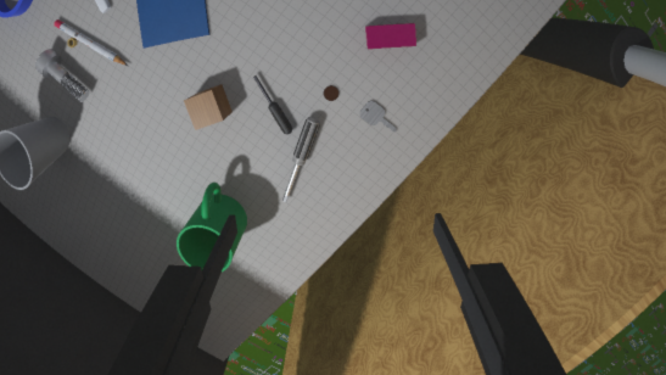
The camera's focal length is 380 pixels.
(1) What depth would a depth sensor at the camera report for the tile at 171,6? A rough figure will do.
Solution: approximately 39 cm
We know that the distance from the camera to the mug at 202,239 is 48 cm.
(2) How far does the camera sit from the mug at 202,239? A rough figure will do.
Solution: 48 cm
